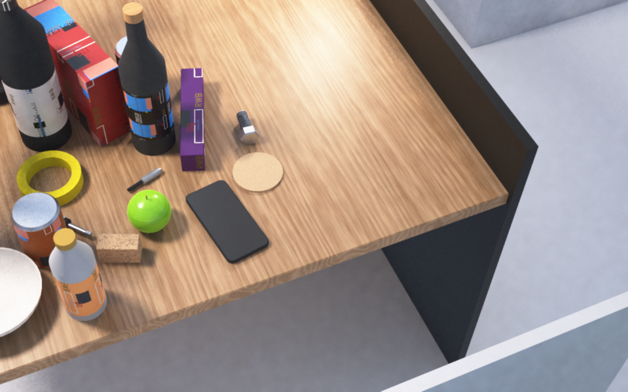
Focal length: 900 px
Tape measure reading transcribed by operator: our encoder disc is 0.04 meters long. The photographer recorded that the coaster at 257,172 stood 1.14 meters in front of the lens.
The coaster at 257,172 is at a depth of 1.14 meters.
